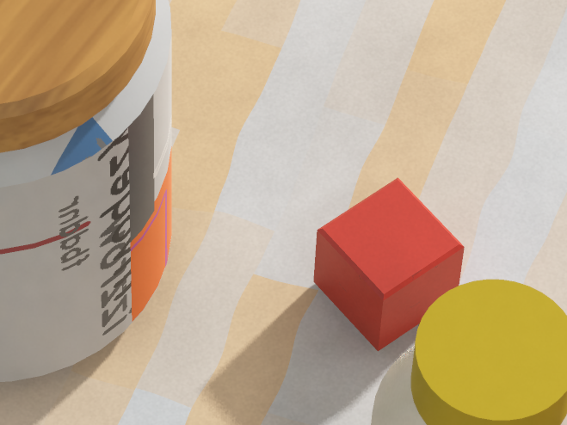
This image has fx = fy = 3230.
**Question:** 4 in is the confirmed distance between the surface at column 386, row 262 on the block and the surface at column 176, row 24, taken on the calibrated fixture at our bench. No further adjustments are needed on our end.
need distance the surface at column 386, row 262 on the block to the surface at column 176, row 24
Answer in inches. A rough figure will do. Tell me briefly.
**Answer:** Straight line: 4 in.

